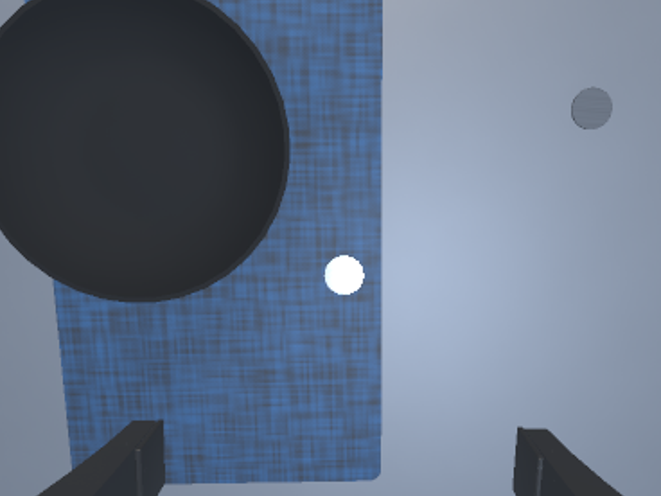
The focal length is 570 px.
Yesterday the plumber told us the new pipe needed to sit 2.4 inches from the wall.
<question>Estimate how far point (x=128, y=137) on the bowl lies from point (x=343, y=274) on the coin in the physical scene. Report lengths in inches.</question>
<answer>Approx. 6 inches.</answer>
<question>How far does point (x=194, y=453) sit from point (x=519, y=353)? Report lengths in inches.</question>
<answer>Approx. 8.9 inches.</answer>
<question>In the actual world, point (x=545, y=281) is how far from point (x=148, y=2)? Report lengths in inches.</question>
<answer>Approx. 11.1 inches.</answer>
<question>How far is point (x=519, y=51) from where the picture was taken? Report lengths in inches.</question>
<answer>Approx. 13.5 inches.</answer>
